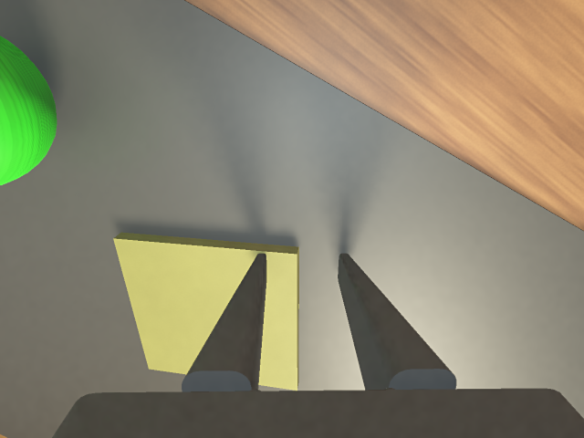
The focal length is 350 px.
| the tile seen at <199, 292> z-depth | 20 cm. |
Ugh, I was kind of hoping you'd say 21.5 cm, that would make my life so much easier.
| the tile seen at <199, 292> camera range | 20 cm. |
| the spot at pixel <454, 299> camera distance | 18.2 cm. |
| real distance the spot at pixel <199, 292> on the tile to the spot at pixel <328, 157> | 10.6 cm. |
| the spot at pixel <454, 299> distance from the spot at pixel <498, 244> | 3.7 cm. |
